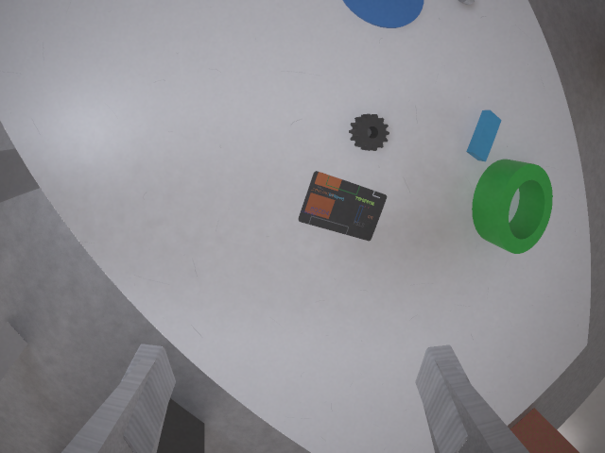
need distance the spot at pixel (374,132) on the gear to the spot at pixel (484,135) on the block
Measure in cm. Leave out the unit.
14.5
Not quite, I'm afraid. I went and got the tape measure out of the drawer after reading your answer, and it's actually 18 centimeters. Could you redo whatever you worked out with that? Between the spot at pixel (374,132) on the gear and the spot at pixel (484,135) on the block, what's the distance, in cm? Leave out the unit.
18
